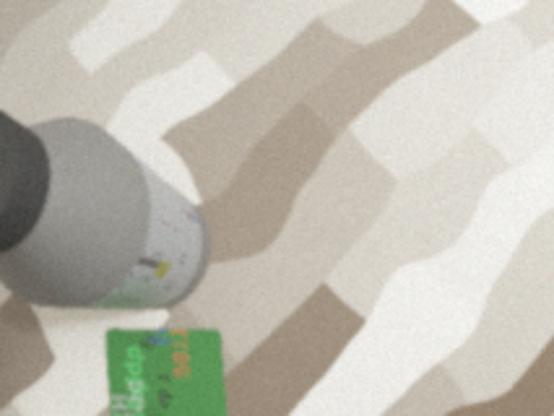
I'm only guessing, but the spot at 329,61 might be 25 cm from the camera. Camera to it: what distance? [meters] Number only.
0.217
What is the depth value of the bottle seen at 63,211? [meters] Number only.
0.106
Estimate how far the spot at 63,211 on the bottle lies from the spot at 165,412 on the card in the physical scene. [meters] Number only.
0.121
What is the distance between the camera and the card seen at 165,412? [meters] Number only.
0.192
